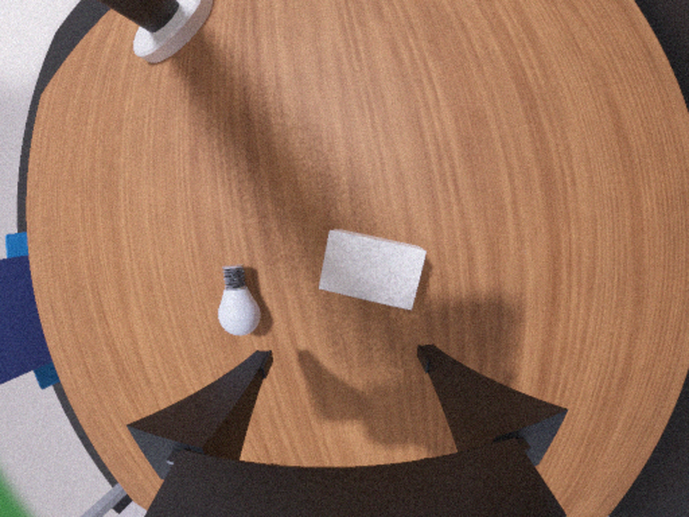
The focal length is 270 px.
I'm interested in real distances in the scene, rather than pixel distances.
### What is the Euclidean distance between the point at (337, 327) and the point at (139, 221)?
184 mm

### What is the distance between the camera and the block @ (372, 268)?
120 mm

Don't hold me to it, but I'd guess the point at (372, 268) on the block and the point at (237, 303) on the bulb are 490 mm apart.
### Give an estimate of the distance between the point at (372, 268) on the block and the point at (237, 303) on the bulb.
80 mm

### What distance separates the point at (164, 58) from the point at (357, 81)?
190 mm

